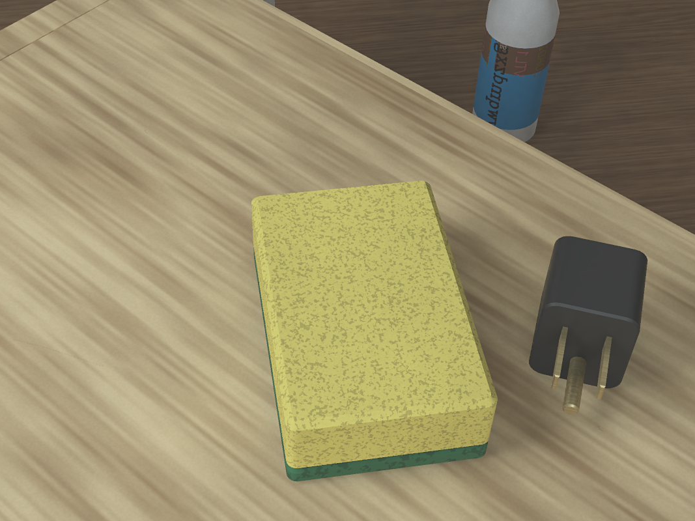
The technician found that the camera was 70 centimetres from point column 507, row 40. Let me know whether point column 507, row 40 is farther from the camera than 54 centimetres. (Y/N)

Y.

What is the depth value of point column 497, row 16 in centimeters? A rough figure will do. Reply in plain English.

Depth: 70 centimetres.

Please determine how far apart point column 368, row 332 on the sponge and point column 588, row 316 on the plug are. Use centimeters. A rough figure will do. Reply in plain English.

Straight line: 6 centimetres.

